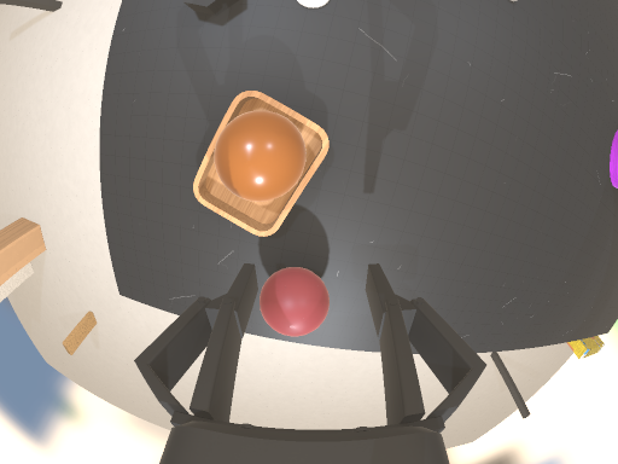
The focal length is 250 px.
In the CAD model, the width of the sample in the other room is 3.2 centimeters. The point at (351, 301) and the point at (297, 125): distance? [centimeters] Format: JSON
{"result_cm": 16.4}

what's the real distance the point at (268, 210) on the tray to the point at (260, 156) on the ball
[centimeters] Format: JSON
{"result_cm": 7.5}

